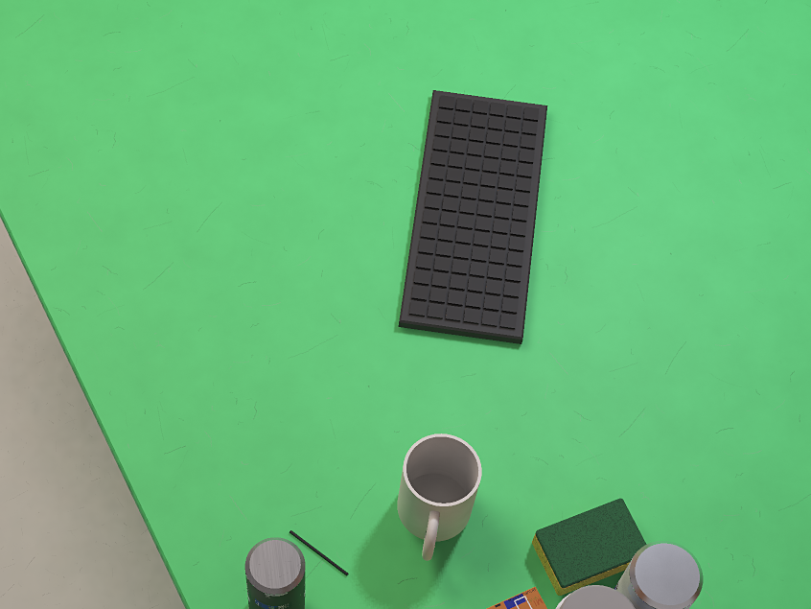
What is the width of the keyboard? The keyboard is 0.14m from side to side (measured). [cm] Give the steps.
Real span ≈ 14.0 cm (your figure)
Answer: 14.0 cm
